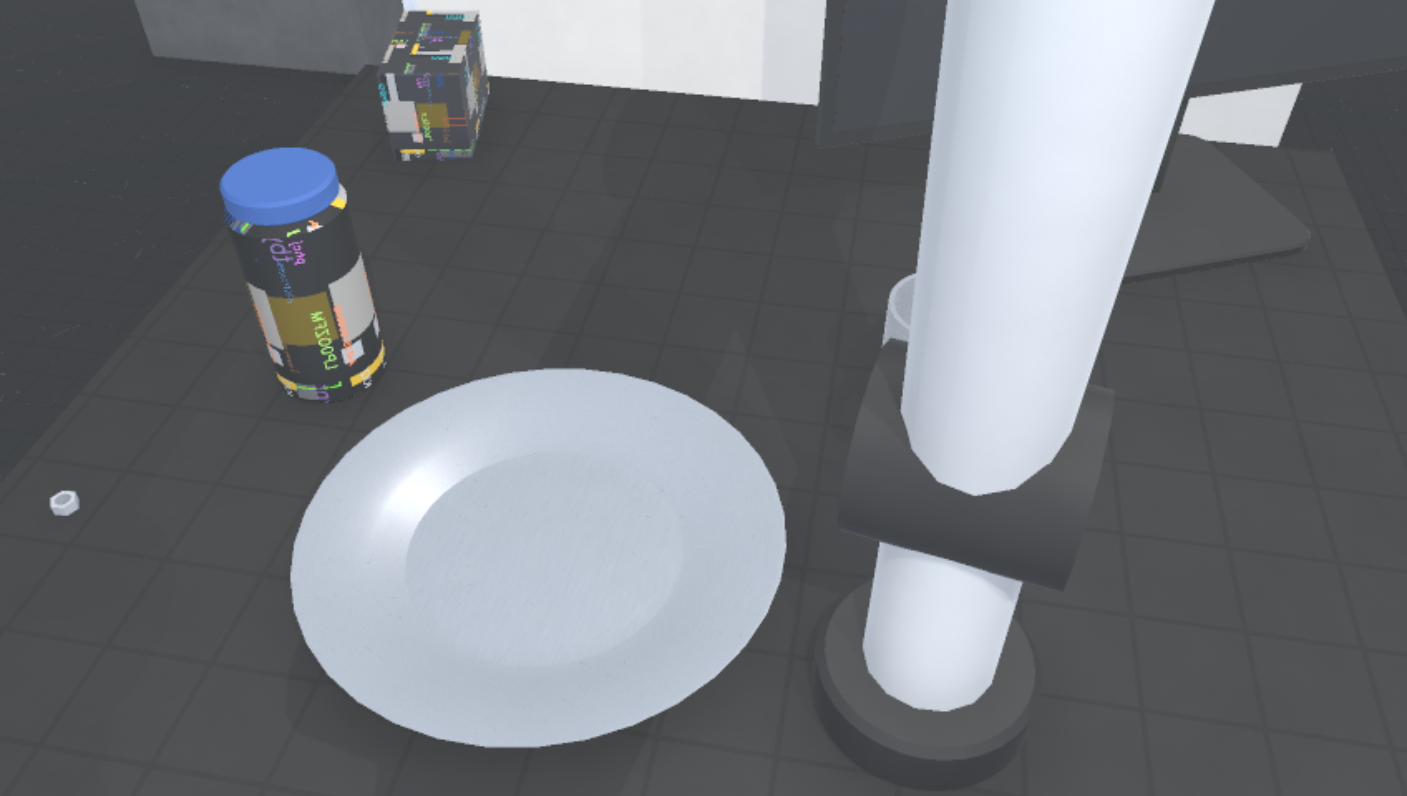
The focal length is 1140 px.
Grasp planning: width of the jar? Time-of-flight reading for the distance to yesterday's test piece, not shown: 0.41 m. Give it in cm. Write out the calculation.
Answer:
Distance ≈ 66.5 cm
Endpoints: (249, 293), (360, 256)
Apparent size = √((360 − 249)² + (293 − 256)²) = 117 px
Actual size = distance × apparent size / focal length = 66.5 × 117 / 1140 = 6.8 cm
